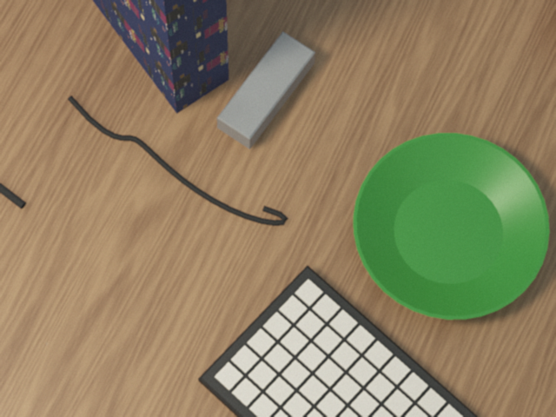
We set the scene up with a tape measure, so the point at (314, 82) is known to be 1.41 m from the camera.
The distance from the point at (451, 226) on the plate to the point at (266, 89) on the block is 0.19 m.
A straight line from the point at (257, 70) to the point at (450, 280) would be 0.24 m long.
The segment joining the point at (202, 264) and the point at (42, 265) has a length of 0.13 m.
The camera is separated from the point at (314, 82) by 1.41 m.
